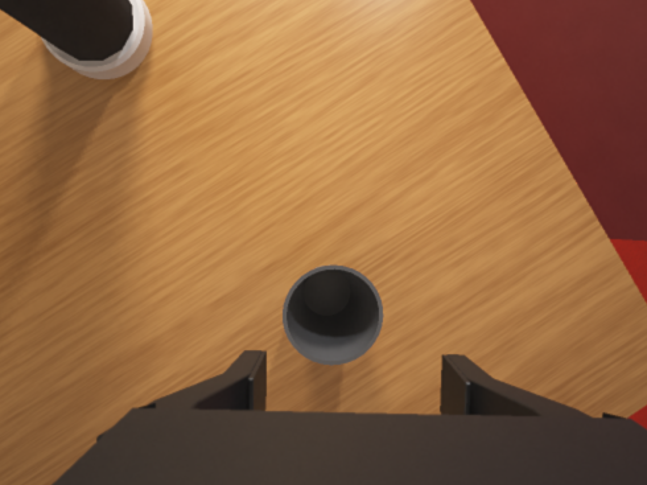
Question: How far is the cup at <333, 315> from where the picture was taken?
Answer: 356 mm

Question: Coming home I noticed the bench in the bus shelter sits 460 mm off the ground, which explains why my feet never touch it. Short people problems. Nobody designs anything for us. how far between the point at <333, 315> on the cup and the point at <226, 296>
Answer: 103 mm

